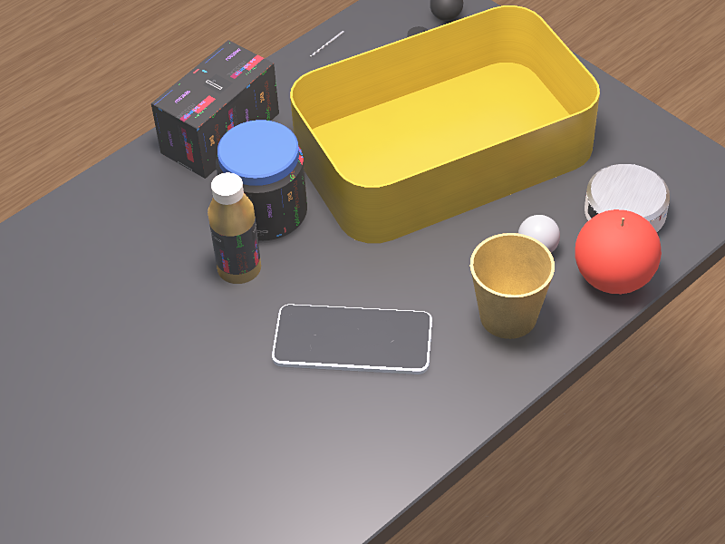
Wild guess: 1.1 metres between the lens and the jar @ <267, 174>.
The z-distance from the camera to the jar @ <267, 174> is 1.43 metres.
